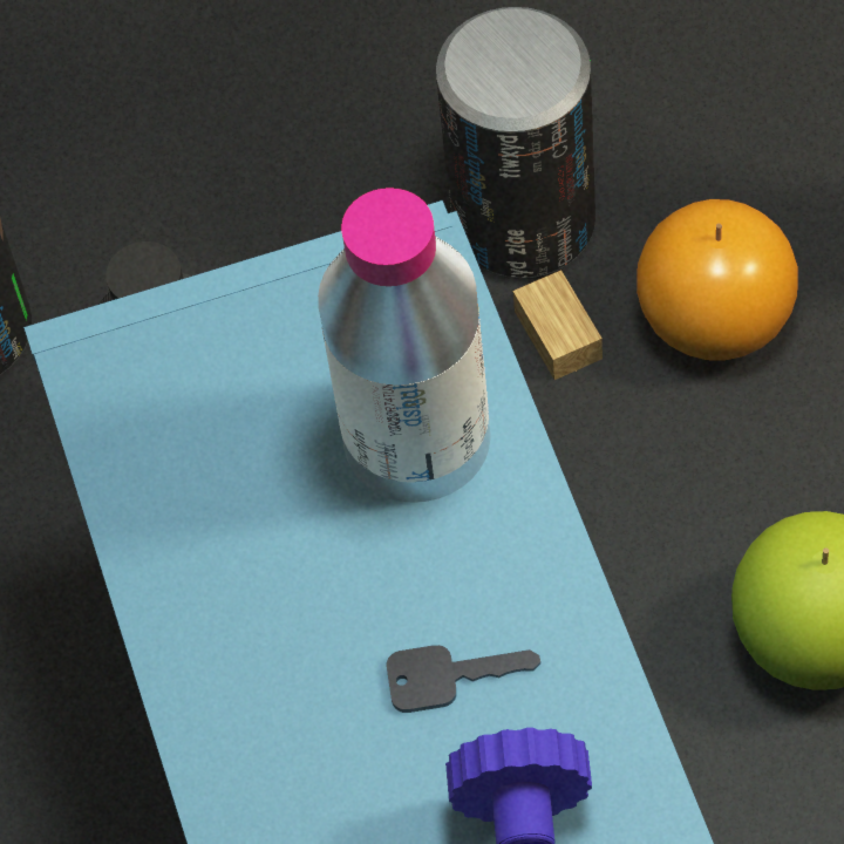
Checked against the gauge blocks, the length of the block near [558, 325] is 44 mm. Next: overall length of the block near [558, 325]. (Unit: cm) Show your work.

Actual size = 4.4 cm (your figure)
So the length is 4.4 cm.
